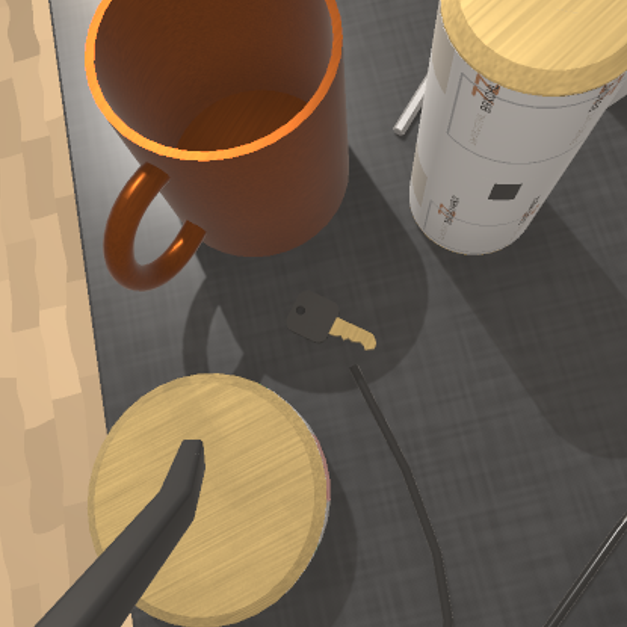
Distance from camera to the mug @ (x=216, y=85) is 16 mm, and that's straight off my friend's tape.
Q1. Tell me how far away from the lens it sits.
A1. I think there's been a mix-up: it looks like 296 mm, not 16 mm.

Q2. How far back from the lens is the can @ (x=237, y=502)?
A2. 237 mm

